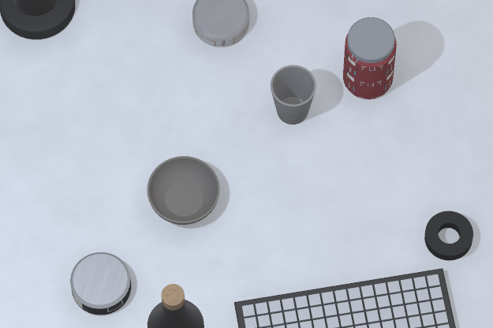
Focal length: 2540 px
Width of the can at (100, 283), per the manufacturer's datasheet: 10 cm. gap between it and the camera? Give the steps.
Real size = 10.0 cm (from the question)
Edges: (70, 283), (130, 283)
Size in pixels = 130 - 70 = 60 px
Depth = focal length * real size / size in pixels = 2540 * 10.0 / 60 = 423.3 cm
